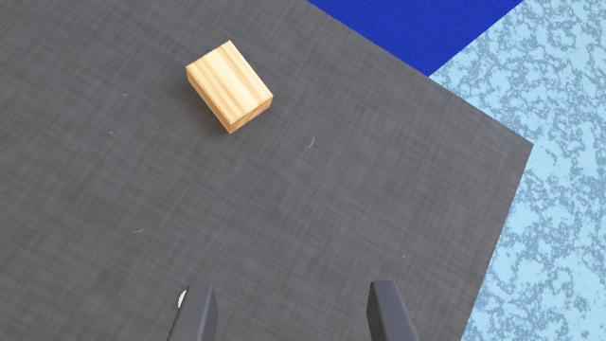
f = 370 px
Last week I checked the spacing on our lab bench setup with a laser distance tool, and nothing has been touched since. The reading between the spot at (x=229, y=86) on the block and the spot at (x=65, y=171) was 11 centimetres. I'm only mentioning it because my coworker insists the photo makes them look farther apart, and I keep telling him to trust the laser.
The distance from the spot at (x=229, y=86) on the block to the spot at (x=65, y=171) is 11 centimetres.
